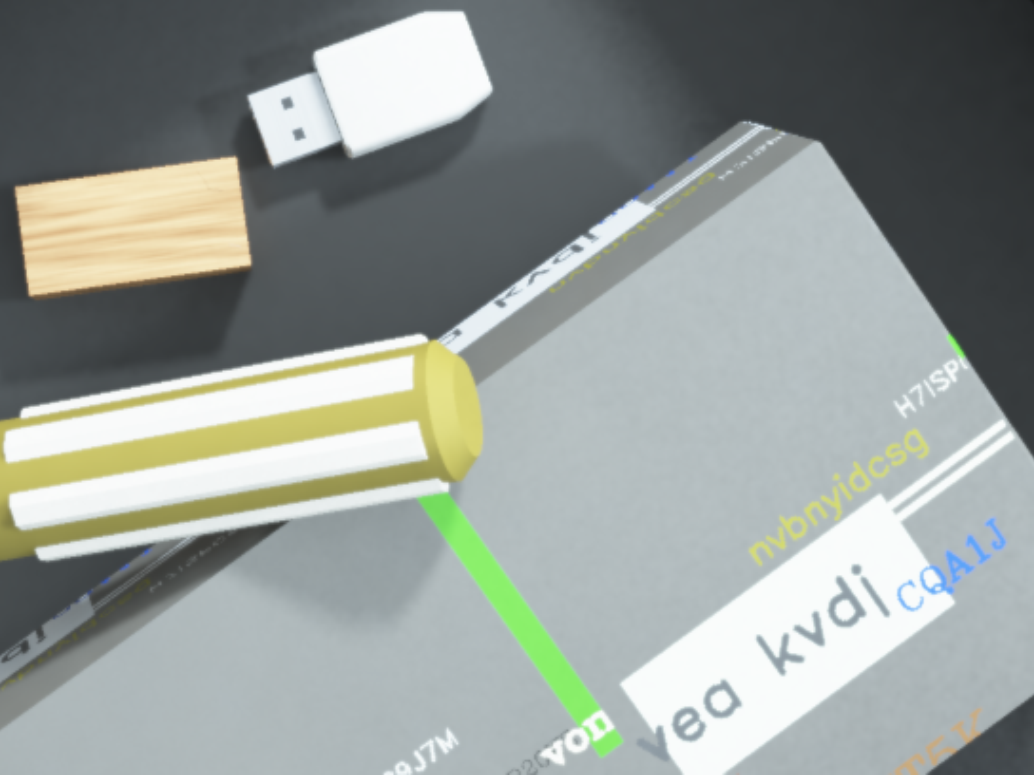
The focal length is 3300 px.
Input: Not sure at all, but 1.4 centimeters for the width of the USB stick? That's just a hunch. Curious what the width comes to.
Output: ~1.8 centimeters
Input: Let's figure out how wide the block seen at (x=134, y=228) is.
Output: ~1.7 centimeters
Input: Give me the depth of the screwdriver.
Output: ~46.3 centimeters
